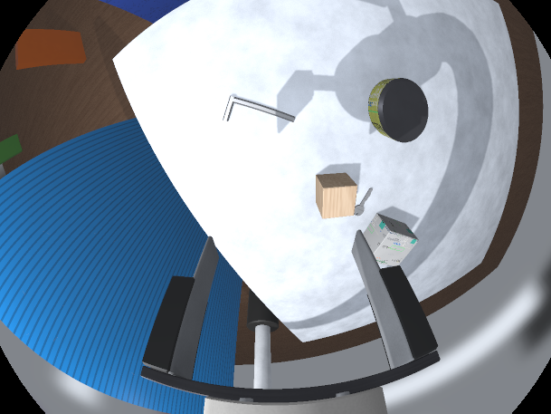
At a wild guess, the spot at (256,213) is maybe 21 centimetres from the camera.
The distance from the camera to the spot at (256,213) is 29.1 centimetres.
